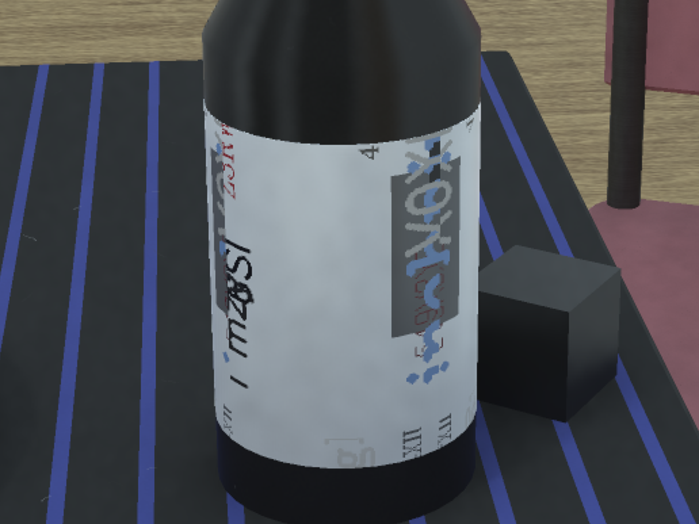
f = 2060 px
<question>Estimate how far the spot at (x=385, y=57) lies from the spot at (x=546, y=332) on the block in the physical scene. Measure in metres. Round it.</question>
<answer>0.1</answer>
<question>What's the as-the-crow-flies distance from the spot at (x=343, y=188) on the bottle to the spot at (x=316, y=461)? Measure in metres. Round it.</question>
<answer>0.06</answer>
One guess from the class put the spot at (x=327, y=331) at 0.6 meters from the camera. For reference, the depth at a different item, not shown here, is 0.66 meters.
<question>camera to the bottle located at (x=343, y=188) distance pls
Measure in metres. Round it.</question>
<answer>0.41</answer>
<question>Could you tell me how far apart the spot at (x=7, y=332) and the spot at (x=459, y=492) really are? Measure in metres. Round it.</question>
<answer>0.14</answer>
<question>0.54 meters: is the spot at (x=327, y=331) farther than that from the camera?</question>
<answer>no</answer>
